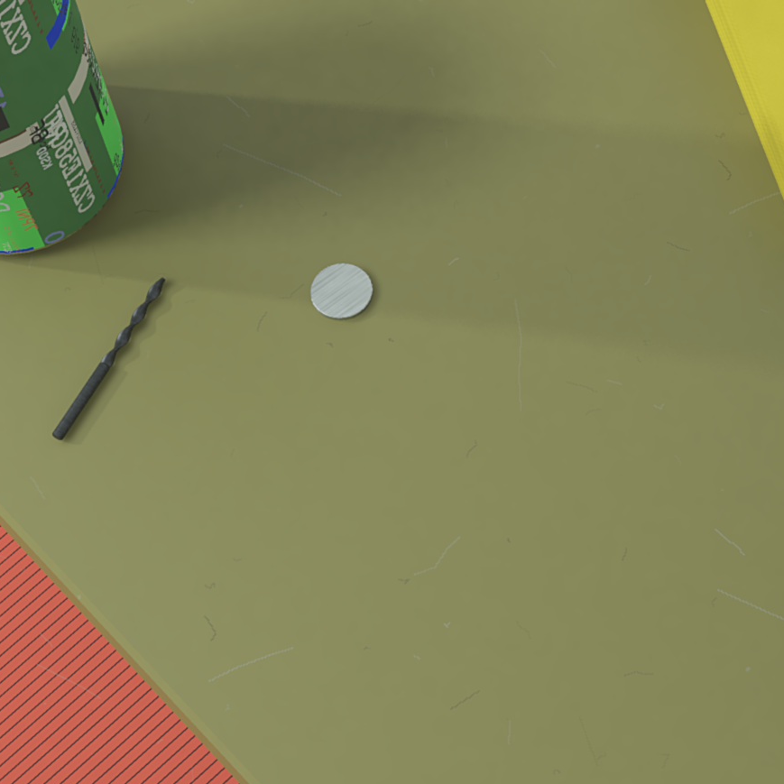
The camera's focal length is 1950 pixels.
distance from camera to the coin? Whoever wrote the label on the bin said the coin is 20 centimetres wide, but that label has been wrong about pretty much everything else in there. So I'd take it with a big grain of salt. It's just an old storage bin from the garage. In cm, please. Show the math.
Physical size ≈ 1.8 cm
Edge pixels: (310, 291), (372, 291)
Size in pixels = 372 - 310 = 62 px
Distance from the camera = focal length * physical size / size in pixels = 1950 * 1.8 / 62 = 56.6 cm
